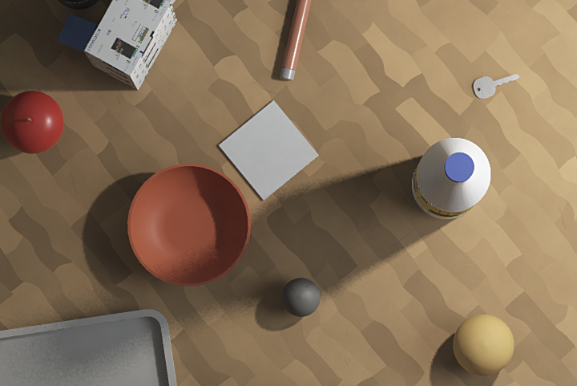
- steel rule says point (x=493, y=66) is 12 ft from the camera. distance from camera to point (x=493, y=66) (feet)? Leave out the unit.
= 12
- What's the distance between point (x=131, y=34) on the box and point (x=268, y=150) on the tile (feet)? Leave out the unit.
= 0.8
